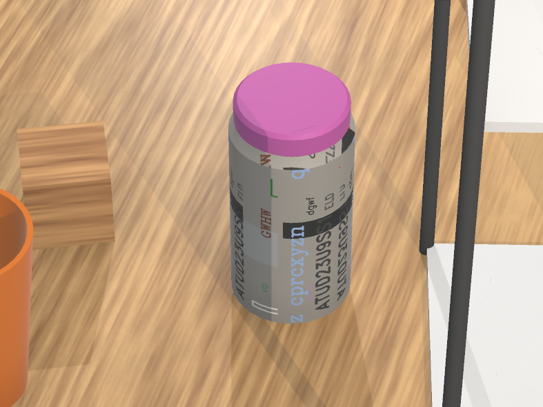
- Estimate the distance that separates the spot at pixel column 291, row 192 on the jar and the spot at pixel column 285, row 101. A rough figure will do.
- roughly 5 cm
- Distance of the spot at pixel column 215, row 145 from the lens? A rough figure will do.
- roughly 134 cm
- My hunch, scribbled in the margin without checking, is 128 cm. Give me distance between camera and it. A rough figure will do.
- roughly 134 cm
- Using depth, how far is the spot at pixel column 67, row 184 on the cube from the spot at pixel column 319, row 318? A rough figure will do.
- roughly 16 cm
